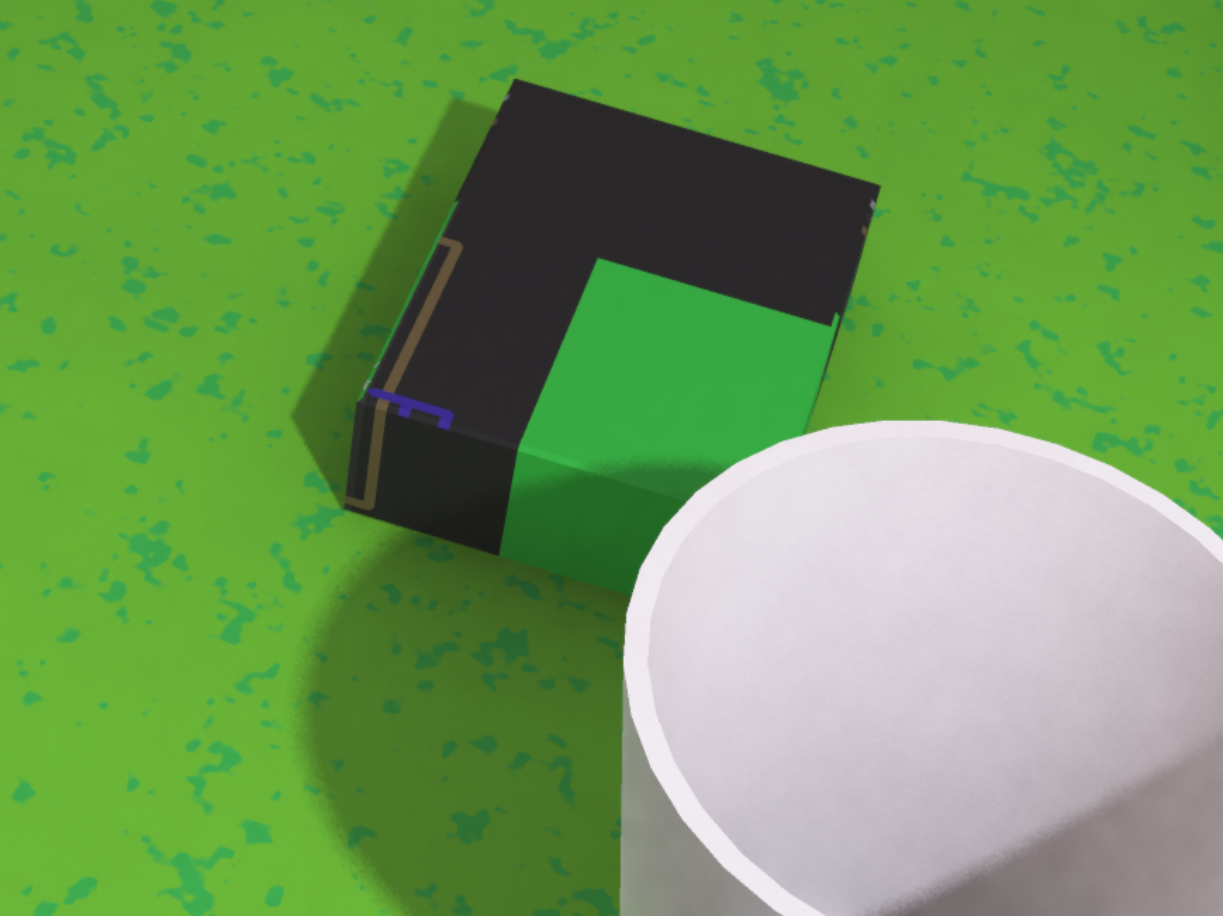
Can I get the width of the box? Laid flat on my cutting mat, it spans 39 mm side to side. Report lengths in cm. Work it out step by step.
Actual span: about 3.9 cm (from the question)
So the width is 3.9 cm.
